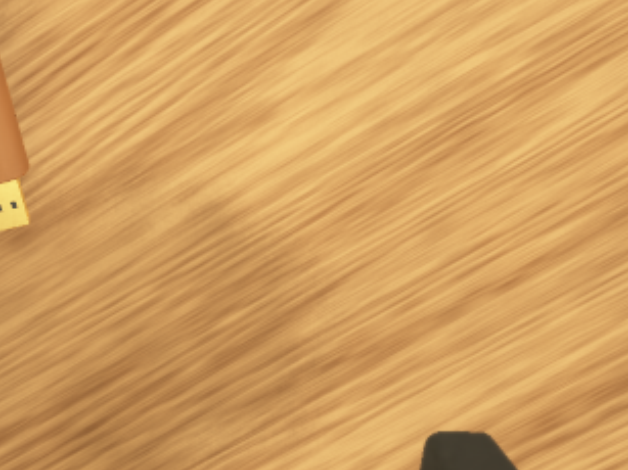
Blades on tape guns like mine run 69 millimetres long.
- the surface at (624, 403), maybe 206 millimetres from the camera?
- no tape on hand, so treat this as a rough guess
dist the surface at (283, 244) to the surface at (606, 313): 89 millimetres.
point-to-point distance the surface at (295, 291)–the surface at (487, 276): 49 millimetres.
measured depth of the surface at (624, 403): 287 millimetres.
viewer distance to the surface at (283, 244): 244 millimetres.
